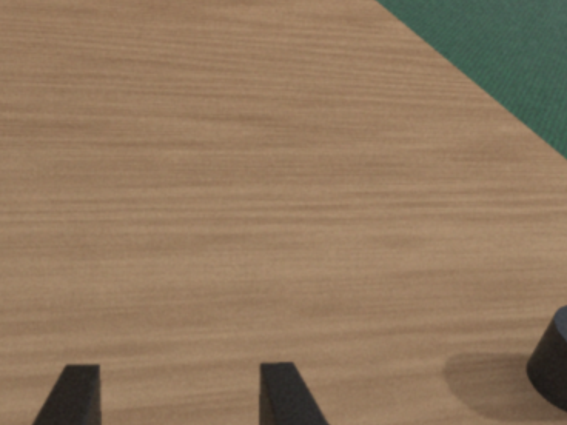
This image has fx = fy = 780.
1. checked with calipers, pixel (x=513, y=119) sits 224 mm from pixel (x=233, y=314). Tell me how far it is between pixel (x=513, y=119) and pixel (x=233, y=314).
224 mm
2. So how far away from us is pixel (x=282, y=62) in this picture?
385 mm
